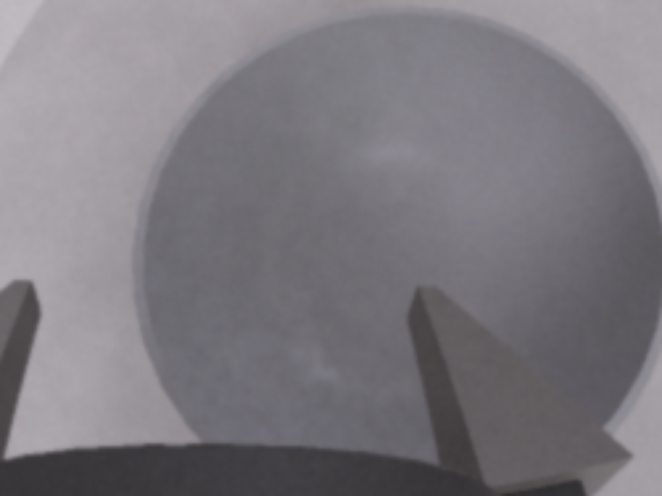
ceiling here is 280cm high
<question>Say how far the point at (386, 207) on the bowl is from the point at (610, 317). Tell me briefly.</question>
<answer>~8.1cm</answer>
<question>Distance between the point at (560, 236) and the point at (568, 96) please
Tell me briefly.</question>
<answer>Approximately 4.1cm.</answer>
